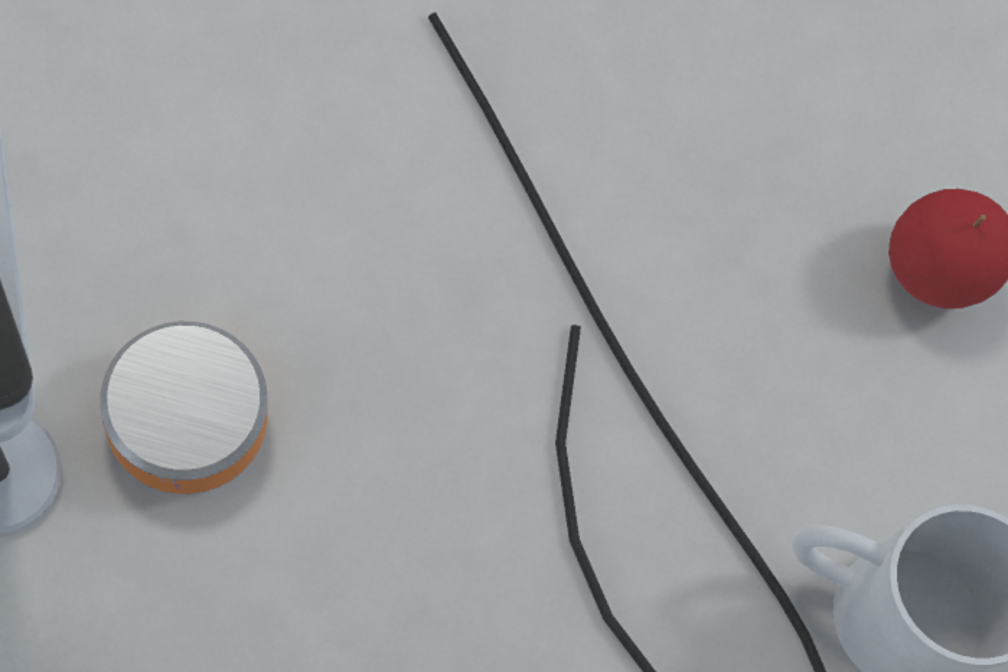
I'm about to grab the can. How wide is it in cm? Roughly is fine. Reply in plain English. roughly 8 cm
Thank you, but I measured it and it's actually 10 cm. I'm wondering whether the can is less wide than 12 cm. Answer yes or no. yes
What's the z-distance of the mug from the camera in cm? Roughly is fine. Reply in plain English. 101 cm from the camera.
